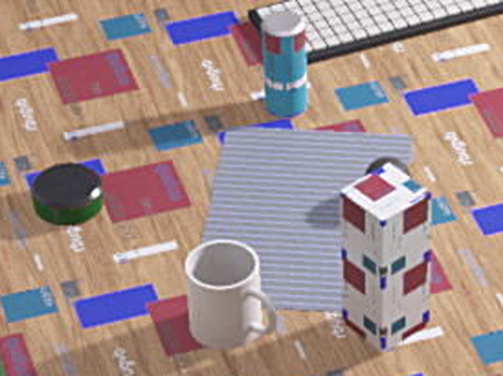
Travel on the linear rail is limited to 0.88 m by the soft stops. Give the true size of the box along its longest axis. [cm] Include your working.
Distance from the camera ≈ 267.1 cm
Edges: (385, 165), (385, 349)
Apparent span = 349 - 165 = 184 px
Focal length ≈ 2410 px
True span = distance from the camera * apparent span / focal length = 267.1 * 184 / 2410 = 20.4 cm
